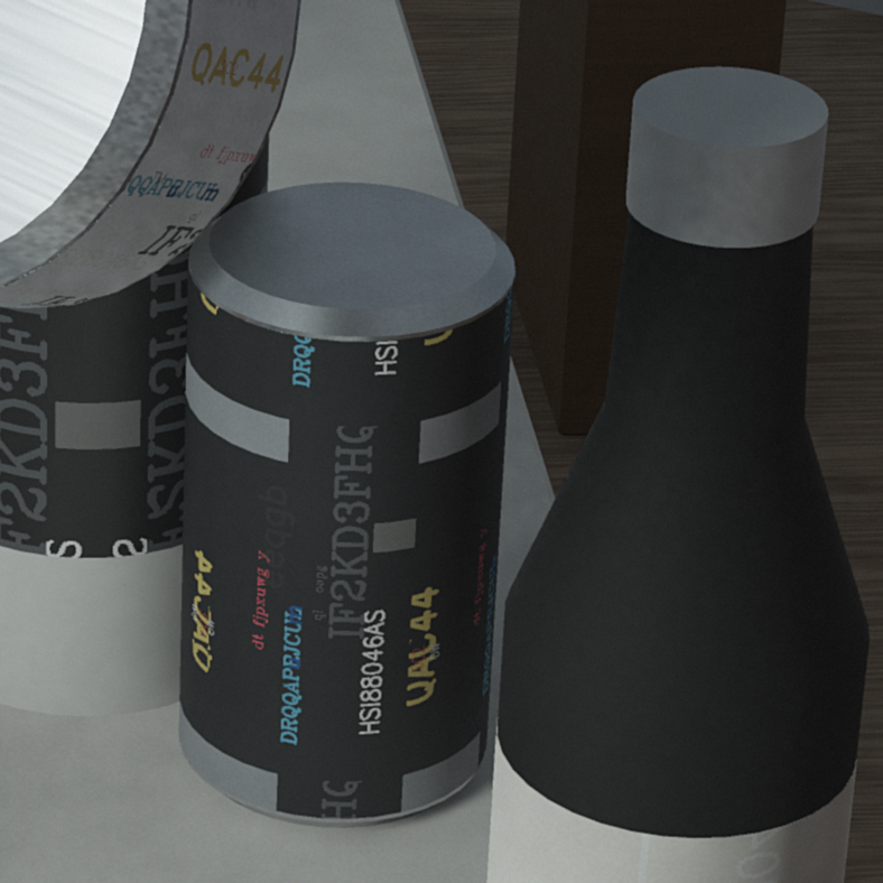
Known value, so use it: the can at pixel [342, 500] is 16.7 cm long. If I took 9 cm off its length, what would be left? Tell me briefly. That comes to 7.7 cm.
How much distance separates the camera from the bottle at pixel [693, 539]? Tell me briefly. The camera is 85.3 cm from the bottle at pixel [693, 539].
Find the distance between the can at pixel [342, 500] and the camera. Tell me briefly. 107.7 cm.
